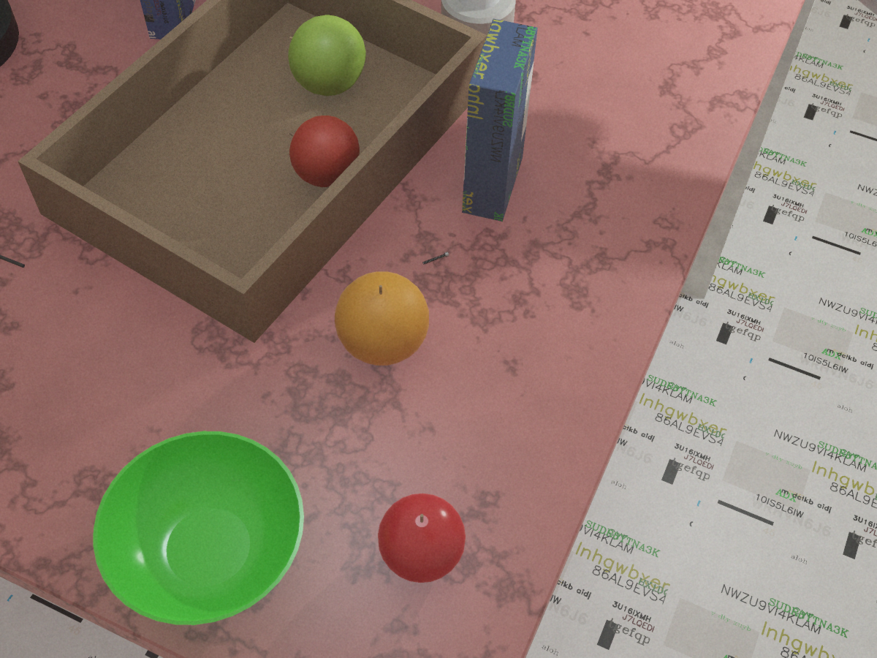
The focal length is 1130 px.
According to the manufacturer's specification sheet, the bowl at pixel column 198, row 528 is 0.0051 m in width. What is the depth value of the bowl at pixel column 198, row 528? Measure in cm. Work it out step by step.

0.0051 m can't be right, so I'll go by the picture.
Actual span ~ 15.7 cm
Opposite edges: (93, 528), (302, 528)
Span in pixels = 302 - 93 = 209 px
Distance = focal length * actual span / span in pixels = 1130 * 15.7 / 209 = 84.9 cm
